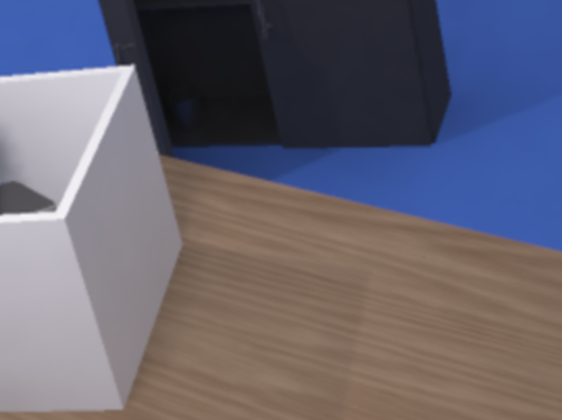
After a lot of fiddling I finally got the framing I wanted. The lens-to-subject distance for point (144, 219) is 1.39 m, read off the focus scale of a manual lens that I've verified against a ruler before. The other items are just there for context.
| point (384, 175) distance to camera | 2.59 m |
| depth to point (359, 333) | 1.34 m |
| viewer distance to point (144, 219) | 1.39 m |
